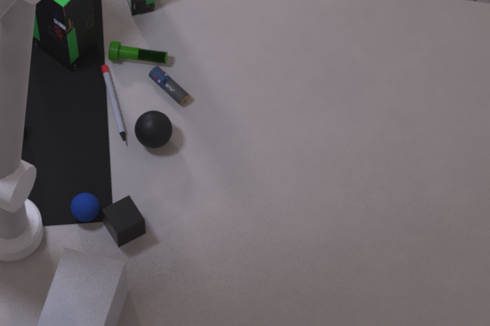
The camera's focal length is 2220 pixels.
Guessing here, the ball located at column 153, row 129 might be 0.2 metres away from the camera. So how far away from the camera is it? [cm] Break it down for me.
Real size ≈ 5.6 cm
Edges: (134, 129), (172, 129)
Apparent size = 172 - 134 = 38 px
Depth = focal length · real size / apparent size = 2220 · 5.6 / 38 = 327.2 cm
